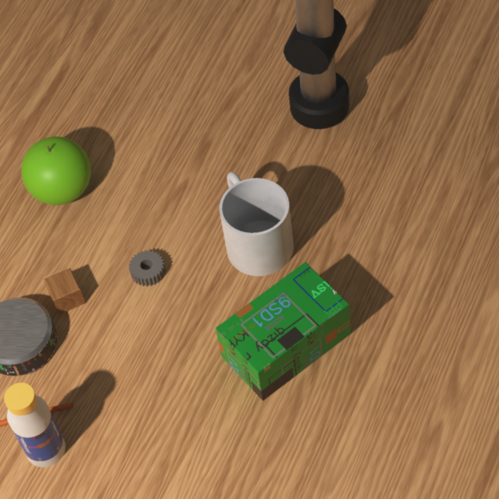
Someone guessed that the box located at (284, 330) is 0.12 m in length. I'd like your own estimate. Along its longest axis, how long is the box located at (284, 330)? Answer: 0.14 m
